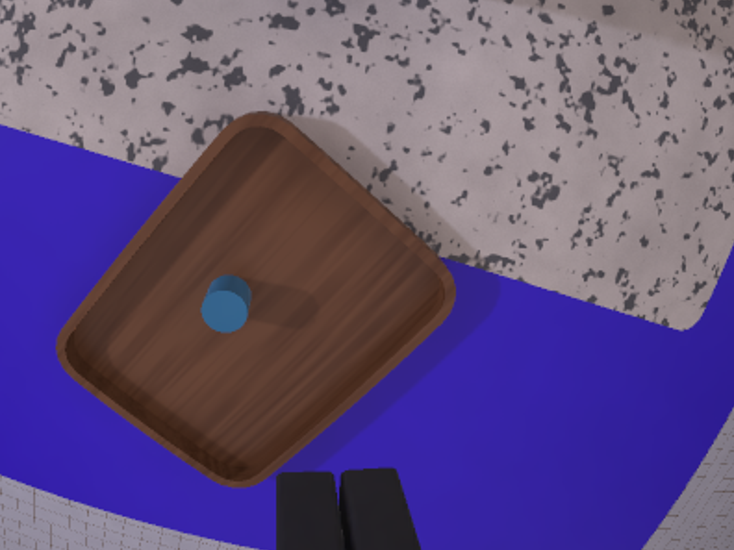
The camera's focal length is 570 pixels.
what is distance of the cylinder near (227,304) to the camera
Somewhere near 26 cm.
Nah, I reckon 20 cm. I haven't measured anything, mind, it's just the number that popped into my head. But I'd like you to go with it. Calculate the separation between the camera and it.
Depth: 26 cm.
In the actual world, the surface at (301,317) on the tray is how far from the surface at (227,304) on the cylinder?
About 4 cm.
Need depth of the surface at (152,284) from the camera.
The camera is 28 cm from the surface at (152,284).
